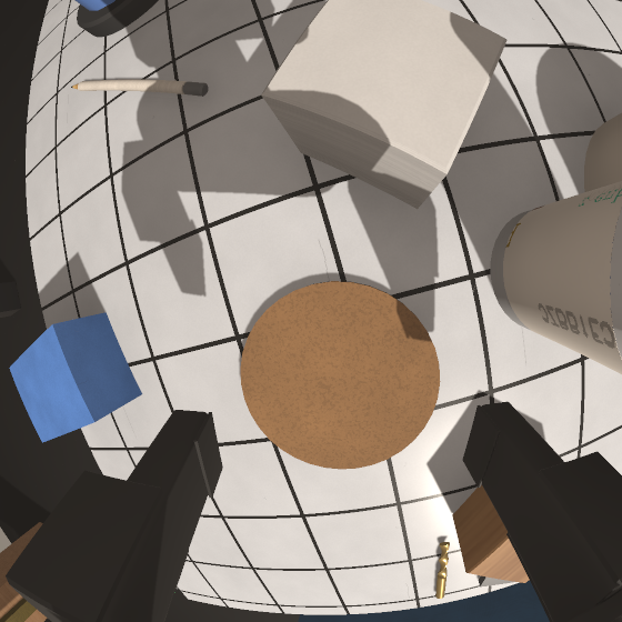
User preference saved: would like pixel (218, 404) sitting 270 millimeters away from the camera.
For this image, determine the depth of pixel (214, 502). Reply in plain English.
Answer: Pixel (214, 502) sits about 173 millimeters away.
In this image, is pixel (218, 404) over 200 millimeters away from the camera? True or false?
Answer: false
